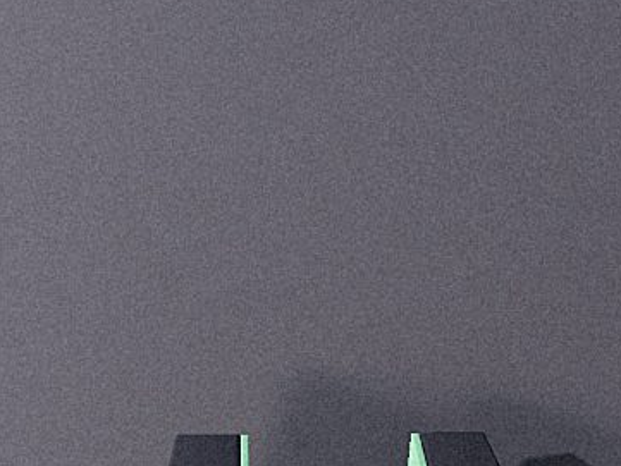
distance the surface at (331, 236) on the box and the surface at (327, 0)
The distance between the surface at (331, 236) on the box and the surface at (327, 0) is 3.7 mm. 3.7 mm can't be right. It looks like about 3.7 centimetres.
